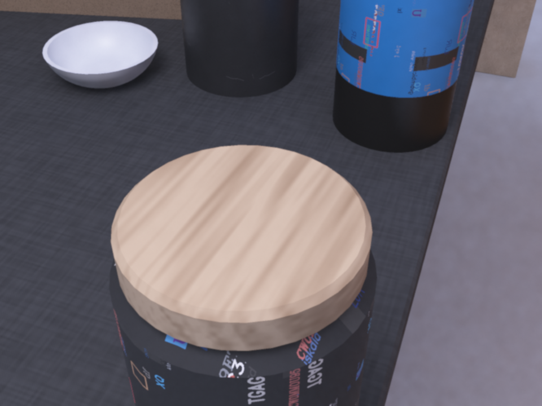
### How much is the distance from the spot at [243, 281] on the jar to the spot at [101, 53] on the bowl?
around 38.1cm

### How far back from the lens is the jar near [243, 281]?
around 17.1cm

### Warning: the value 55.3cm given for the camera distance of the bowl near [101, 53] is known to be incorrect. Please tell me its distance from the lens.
around 50.7cm

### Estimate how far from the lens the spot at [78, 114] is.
around 45.3cm

